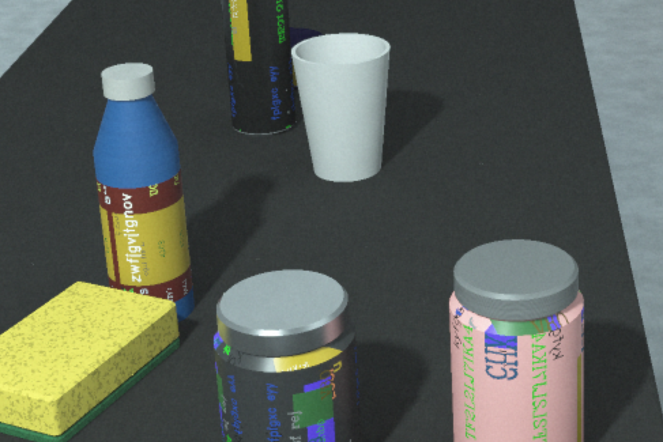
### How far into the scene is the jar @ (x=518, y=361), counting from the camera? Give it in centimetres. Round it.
69 cm

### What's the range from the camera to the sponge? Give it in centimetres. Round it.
78 cm

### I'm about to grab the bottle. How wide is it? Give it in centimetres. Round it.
5 cm

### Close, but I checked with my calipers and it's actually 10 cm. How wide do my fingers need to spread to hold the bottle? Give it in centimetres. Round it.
10 cm

